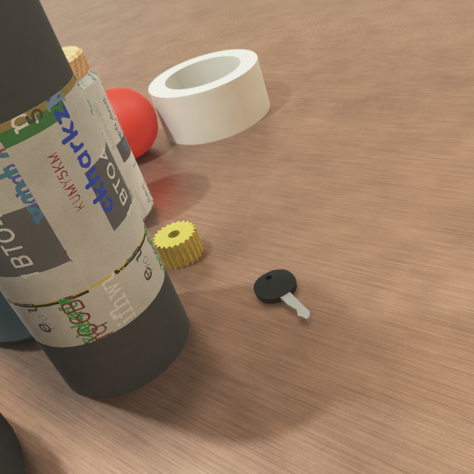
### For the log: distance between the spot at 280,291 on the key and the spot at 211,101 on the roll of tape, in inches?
9.4 inches

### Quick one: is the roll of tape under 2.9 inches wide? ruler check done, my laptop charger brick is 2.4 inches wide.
No

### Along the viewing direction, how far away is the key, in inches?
12.4 inches

